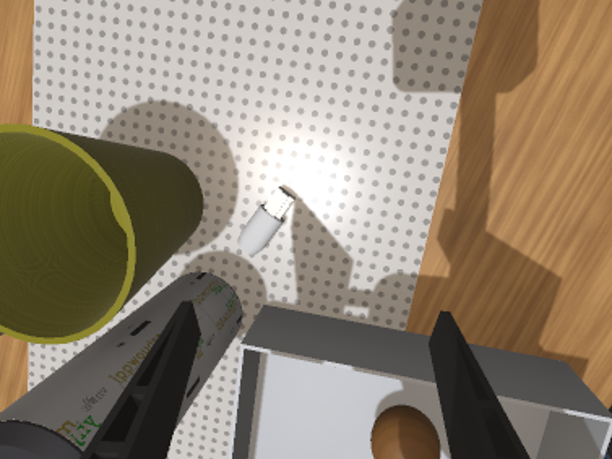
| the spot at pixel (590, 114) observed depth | 186 millimeters |
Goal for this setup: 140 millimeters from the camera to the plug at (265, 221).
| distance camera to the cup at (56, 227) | 203 millimeters |
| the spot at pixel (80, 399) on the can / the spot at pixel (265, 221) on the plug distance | 117 millimeters |
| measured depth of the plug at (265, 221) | 215 millimeters |
